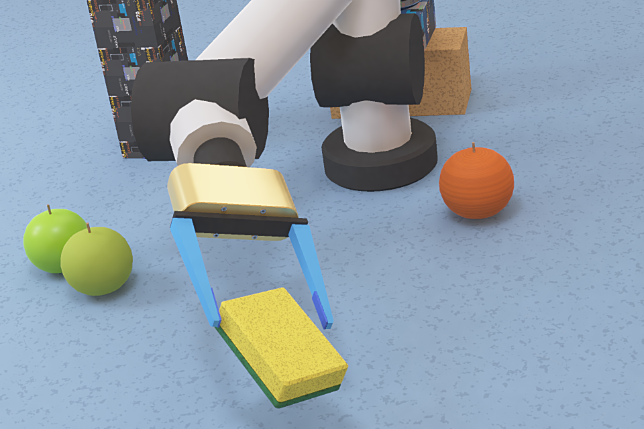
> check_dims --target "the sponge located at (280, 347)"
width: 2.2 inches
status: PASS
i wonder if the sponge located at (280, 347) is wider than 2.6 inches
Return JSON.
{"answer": false}

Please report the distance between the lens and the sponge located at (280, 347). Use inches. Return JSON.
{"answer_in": 31}

